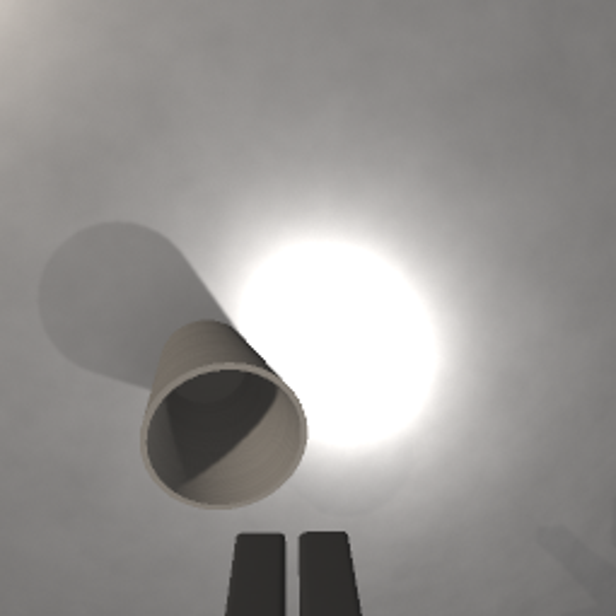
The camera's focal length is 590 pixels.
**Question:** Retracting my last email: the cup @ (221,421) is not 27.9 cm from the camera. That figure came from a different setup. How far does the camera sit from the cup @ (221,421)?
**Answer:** Around 31.5 cm

